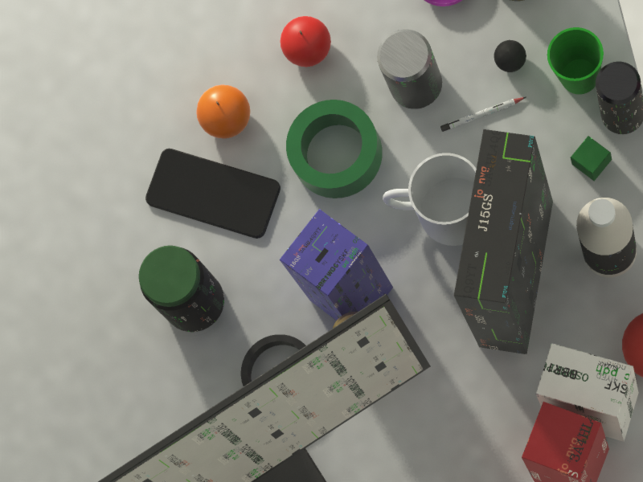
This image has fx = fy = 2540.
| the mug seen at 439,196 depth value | 3.12 m |
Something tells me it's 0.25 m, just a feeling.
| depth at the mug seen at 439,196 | 3.12 m |
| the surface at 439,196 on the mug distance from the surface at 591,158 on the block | 0.19 m |
